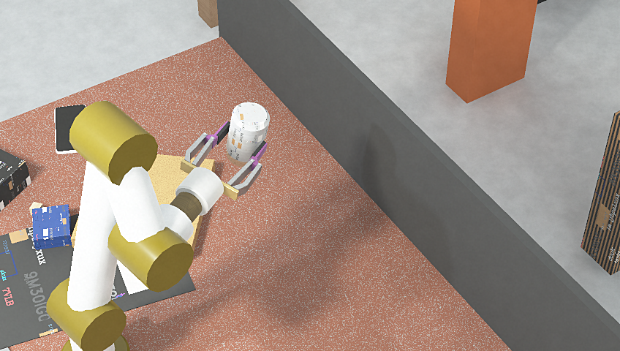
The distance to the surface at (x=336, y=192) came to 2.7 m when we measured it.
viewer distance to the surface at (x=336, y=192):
2.7 m
